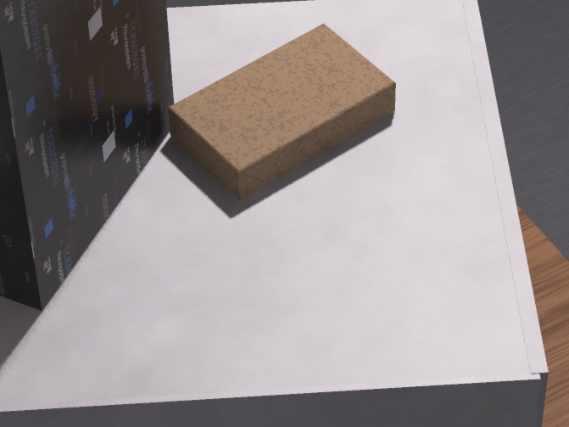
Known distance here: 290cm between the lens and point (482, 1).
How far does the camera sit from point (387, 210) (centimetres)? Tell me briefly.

The camera is 109.6 cm from point (387, 210).

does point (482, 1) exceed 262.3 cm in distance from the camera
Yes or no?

Yes

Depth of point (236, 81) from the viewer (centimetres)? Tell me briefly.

Depth: 113.3 cm.

